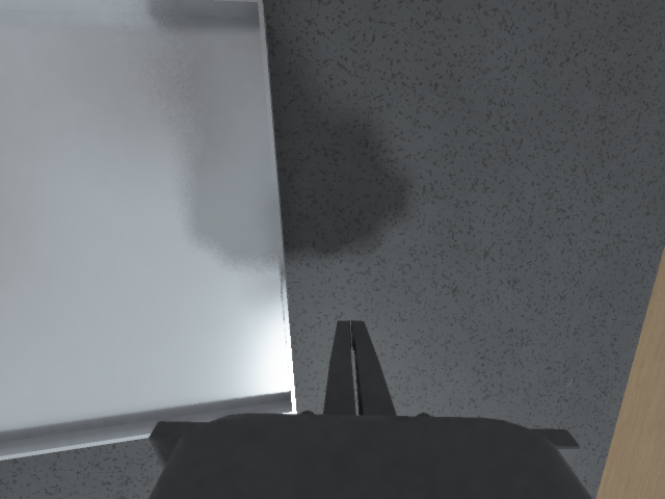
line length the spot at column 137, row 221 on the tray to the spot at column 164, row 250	2.3 centimetres
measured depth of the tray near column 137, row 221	16.8 centimetres
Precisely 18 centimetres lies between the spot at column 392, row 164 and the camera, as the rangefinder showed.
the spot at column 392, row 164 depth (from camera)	18 centimetres
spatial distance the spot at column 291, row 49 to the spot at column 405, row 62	7.4 centimetres
